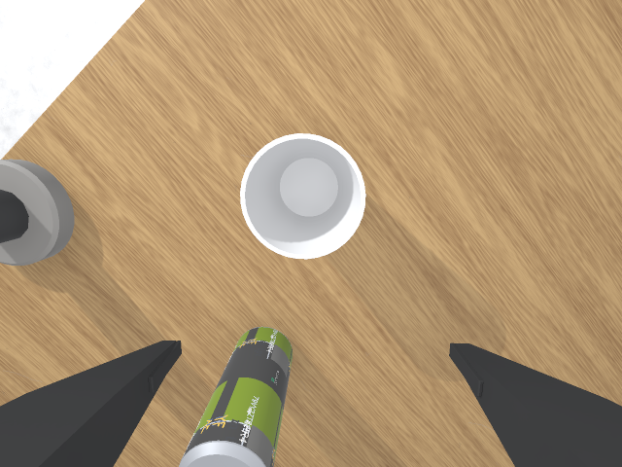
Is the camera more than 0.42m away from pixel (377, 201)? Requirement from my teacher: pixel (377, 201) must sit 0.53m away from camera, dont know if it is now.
no
